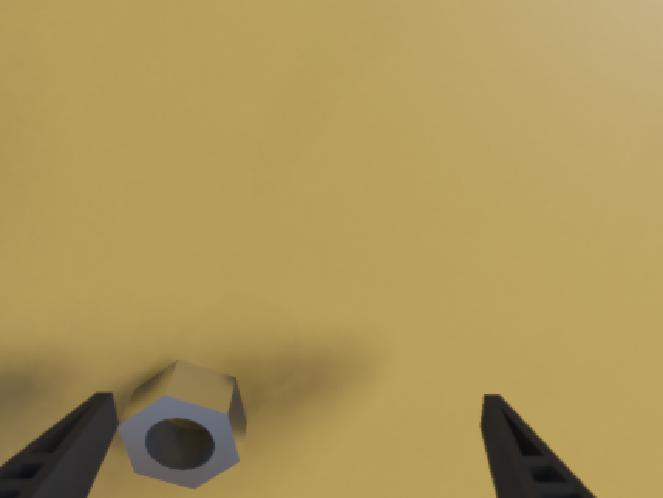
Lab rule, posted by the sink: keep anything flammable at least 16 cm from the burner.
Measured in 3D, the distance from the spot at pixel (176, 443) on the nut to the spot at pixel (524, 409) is 9.1 cm.
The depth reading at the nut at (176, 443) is 14.6 cm.
